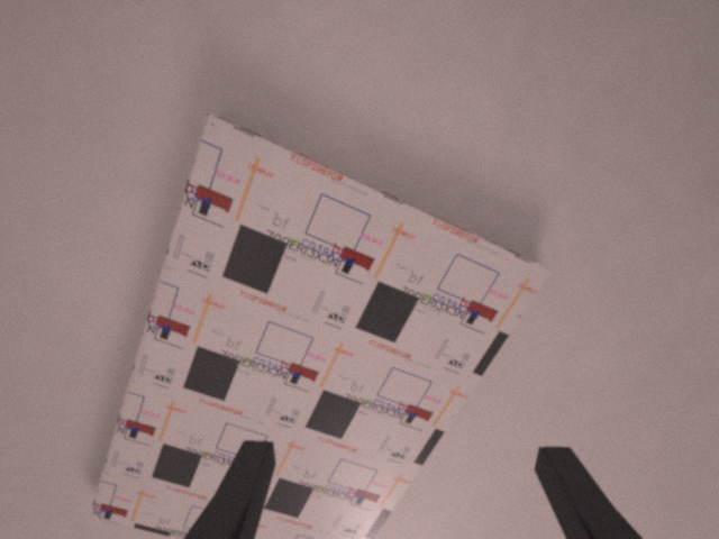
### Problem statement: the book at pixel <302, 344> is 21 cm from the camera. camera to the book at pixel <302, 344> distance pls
Based on your figure, 21 cm.

